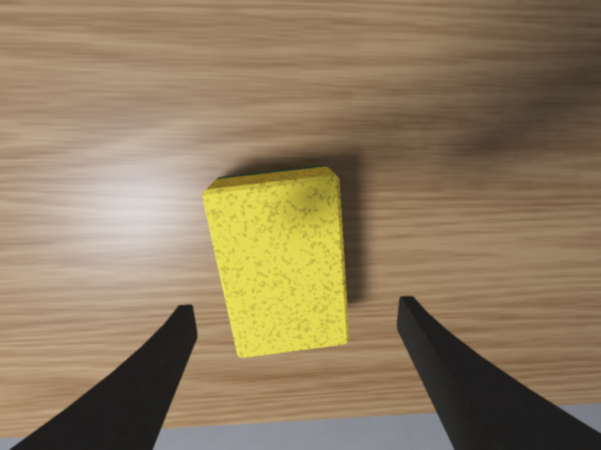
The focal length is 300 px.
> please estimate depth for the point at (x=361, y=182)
Approx. 0.19m
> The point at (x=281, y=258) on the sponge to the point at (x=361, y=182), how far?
Approx. 0.071m
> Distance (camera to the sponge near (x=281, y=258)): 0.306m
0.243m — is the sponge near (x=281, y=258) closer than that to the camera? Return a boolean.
False
